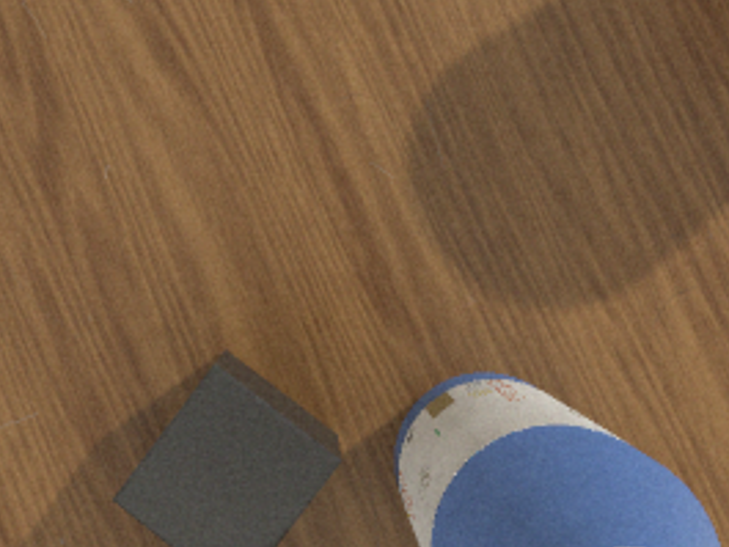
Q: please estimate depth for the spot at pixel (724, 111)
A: 29.3 cm from the camera.
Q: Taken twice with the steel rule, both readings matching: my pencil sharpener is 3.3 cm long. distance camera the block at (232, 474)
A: The depth is 25 cm.
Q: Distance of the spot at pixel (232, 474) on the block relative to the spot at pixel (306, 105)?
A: Around 11.2 cm.
